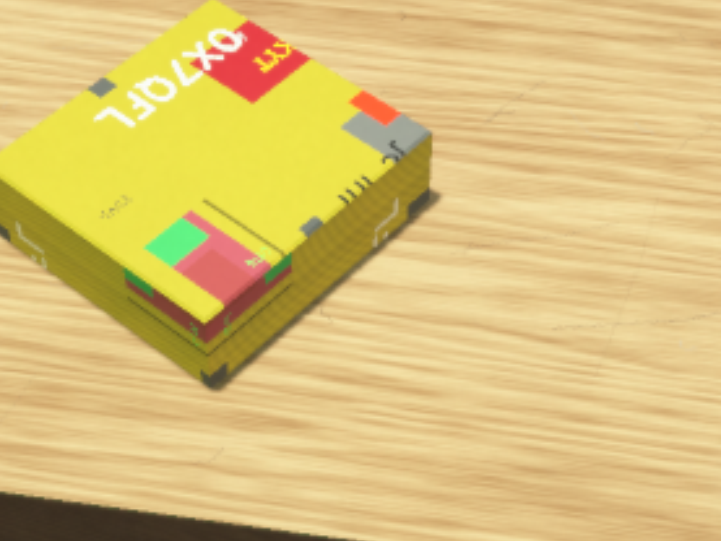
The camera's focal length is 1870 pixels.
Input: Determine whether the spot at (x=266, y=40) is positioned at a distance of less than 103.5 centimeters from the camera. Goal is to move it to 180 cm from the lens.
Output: yes
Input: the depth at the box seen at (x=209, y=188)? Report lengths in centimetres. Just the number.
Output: 44.5
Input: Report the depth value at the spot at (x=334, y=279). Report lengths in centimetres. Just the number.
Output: 45.9
